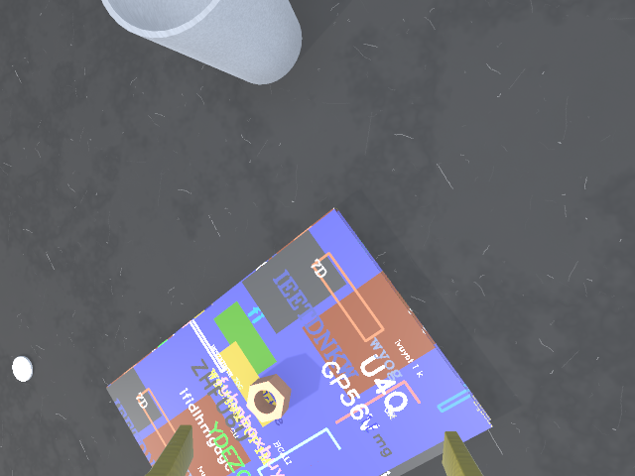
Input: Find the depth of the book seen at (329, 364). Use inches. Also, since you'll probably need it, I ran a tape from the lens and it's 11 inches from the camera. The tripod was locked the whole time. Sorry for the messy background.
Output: 11 inches
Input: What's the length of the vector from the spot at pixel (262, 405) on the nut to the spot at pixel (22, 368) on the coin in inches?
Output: approx. 10 inches
